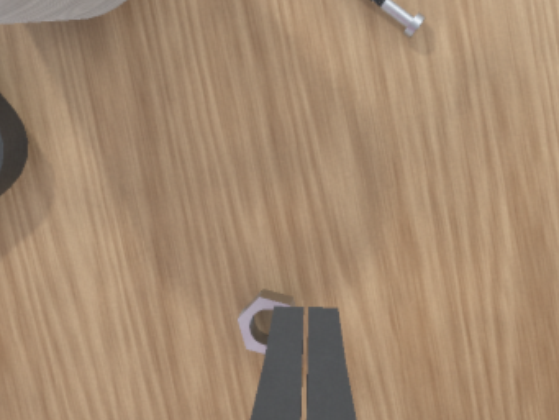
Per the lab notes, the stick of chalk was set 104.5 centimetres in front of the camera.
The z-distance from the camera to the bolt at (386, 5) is 18.2 centimetres.
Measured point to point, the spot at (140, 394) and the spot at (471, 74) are 13.9 centimetres apart.
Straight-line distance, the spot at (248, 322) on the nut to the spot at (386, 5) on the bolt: 9.8 centimetres.
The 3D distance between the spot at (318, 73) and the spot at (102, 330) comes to 10.3 centimetres.
